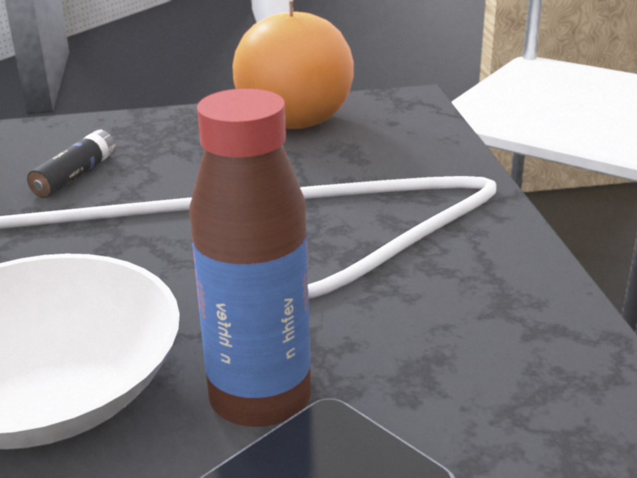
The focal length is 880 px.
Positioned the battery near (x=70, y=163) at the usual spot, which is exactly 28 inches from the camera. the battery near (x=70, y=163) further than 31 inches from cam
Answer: no
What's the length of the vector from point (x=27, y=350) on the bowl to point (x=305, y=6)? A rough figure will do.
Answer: 196 inches
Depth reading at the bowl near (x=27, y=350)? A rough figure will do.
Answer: 20 inches
